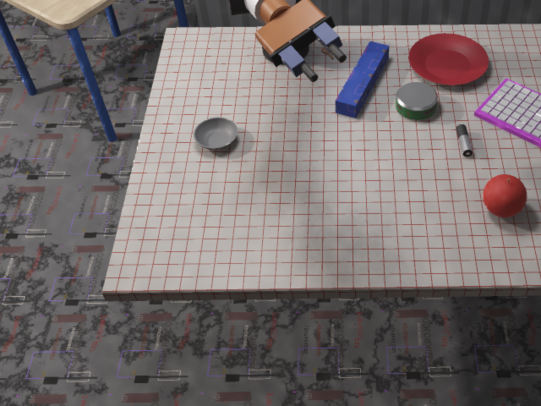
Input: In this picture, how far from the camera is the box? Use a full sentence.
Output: Along the camera's viewing axis, the box is 1.49 meters out.
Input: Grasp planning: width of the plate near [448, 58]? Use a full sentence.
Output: The span of the plate near [448, 58] from edge to edge is 0.17 meters.
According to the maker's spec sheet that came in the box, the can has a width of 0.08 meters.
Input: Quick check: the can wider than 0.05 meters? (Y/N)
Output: Y
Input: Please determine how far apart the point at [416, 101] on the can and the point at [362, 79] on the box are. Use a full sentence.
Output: Taking depth into account, the point at [416, 101] on the can and the point at [362, 79] on the box are 0.12 meters apart.
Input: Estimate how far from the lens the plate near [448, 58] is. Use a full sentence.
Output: The depth of the plate near [448, 58] is 1.55 meters.
